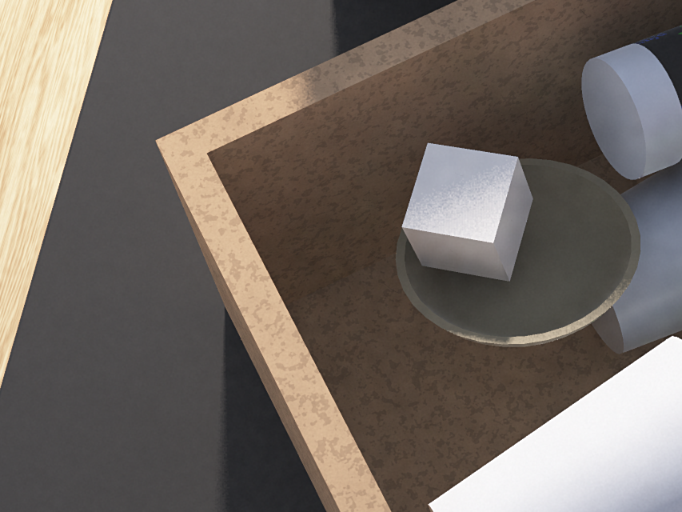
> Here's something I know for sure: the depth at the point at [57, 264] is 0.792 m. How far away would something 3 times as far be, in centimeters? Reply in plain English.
That would be 237.6 cm.
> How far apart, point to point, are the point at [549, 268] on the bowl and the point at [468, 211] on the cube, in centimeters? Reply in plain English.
It comes to 5.3 cm.
